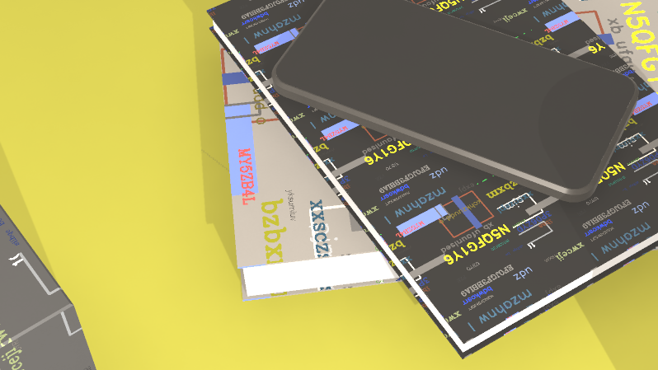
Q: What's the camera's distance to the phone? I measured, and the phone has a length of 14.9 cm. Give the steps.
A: Real span = 14.9 cm (from the question)
Edges: (302, 29), (616, 146)
Apparent span = √((616 - 302)² + (146 - 29)²) = 335 px
Focal length ≈ 1300 px
Depth = focal length × real span / apparent span = 1300 × 14.9 / 335 = 57.8 cm
